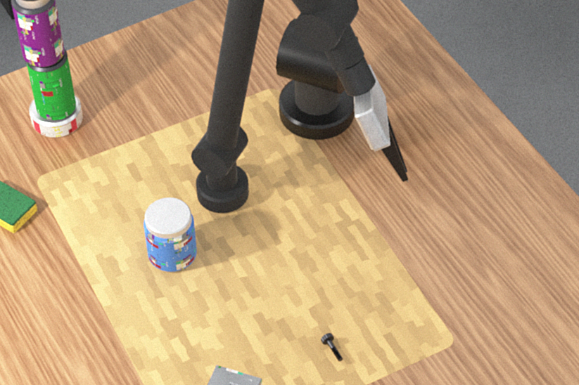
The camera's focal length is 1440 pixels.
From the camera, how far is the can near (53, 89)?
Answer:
Its depth is about 2.3 metres.
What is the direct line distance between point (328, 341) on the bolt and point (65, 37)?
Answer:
I get 1.57 metres.
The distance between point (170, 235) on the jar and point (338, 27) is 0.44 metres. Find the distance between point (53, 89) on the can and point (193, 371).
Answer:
0.53 metres
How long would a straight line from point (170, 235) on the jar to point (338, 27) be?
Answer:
From what you told me, 0.44 metres.
